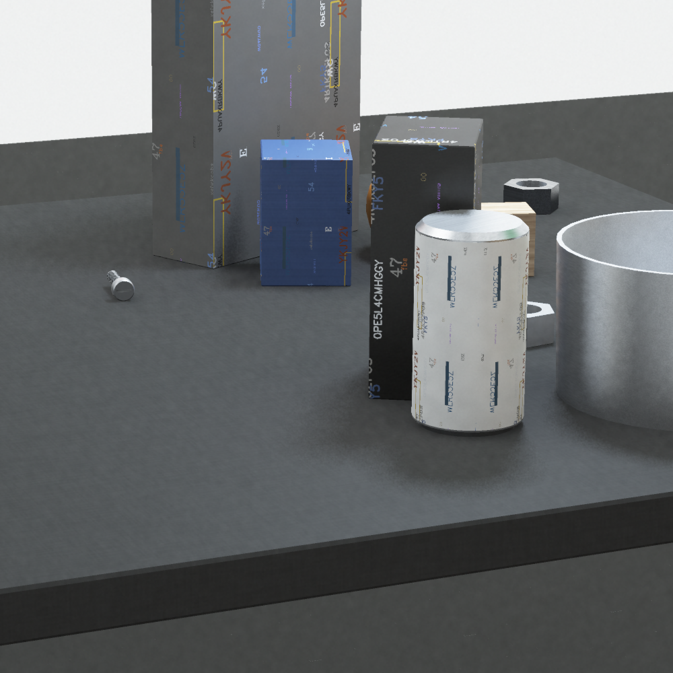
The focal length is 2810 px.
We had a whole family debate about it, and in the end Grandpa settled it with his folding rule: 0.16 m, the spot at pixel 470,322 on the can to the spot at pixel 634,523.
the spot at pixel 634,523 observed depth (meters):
1.54
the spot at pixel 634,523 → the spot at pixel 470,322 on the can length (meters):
0.16
